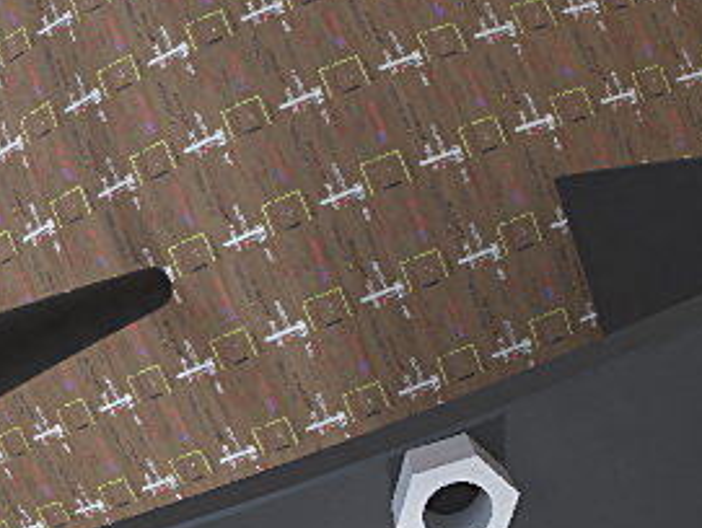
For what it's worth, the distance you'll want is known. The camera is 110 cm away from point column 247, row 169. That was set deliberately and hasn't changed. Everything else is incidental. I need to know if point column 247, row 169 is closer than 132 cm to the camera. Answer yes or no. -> Yes
